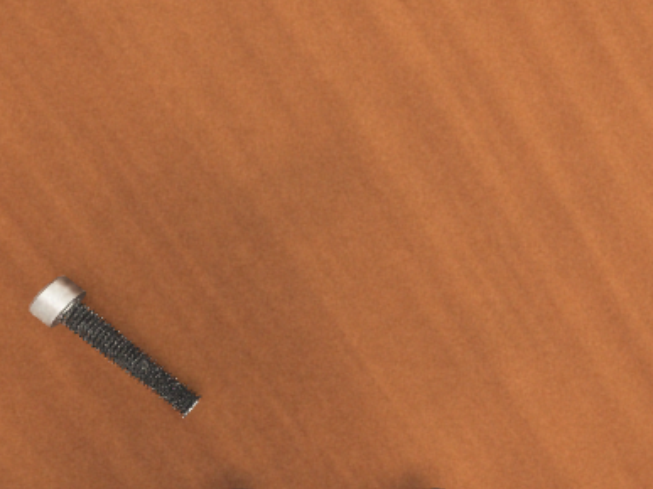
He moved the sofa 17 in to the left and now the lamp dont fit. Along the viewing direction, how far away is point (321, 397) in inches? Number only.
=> 5.4
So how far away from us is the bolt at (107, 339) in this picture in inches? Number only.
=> 5.2
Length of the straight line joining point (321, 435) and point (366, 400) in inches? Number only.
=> 0.5
